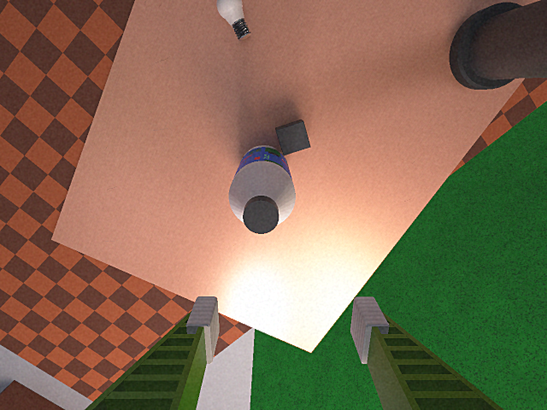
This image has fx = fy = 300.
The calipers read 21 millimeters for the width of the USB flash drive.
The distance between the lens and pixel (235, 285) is 470 millimeters.
